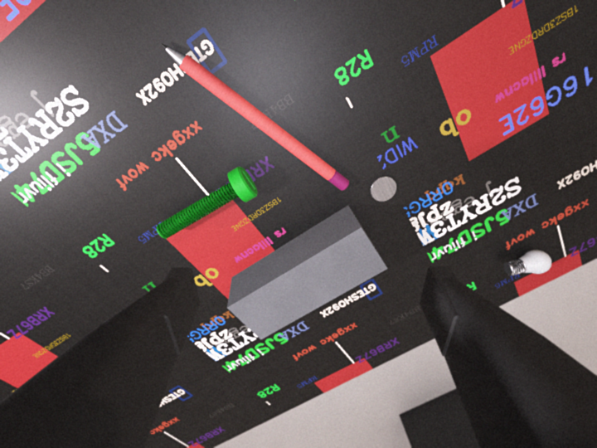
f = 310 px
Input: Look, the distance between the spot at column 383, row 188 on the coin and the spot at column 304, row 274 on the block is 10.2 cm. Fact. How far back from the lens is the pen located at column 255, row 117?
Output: 22.9 cm.
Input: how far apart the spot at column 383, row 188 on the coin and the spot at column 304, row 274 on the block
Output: 10.2 cm.
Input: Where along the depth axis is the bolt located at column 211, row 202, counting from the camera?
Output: 24.7 cm.
